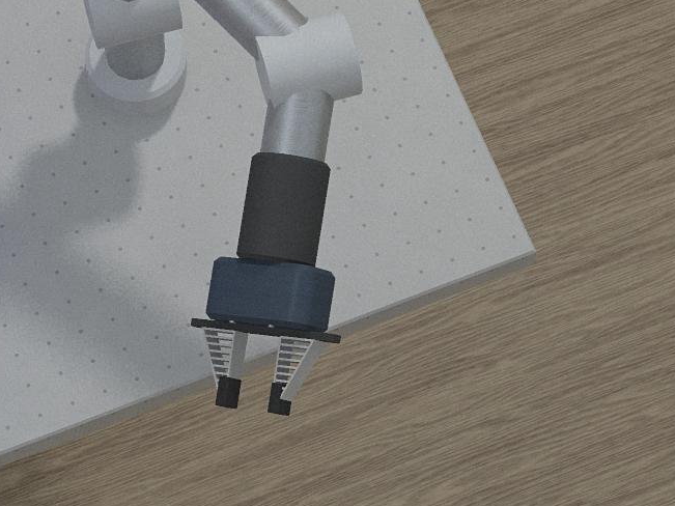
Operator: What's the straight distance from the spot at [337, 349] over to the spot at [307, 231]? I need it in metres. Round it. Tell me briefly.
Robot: roughly 1.2 m
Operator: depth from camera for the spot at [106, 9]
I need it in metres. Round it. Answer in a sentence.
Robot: That's 2.3 m.
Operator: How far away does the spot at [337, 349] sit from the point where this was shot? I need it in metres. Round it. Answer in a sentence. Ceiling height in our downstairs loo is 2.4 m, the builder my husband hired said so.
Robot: I'd estimate 3.3 m.
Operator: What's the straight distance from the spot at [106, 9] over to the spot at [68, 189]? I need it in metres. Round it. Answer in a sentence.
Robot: It comes to 0.2 m.
